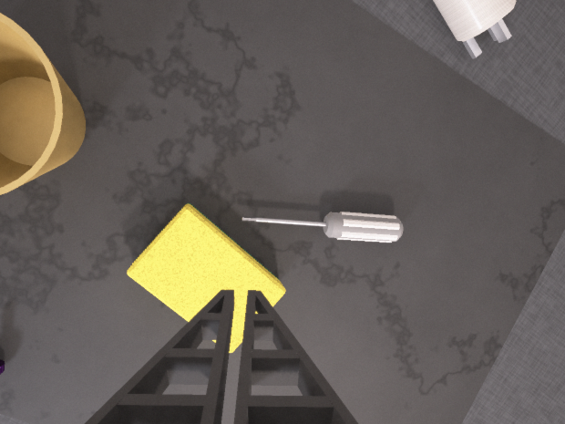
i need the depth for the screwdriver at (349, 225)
27.7 cm.
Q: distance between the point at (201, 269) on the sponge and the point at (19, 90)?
15.7 cm.
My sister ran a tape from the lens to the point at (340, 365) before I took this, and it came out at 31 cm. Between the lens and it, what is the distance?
31 cm.
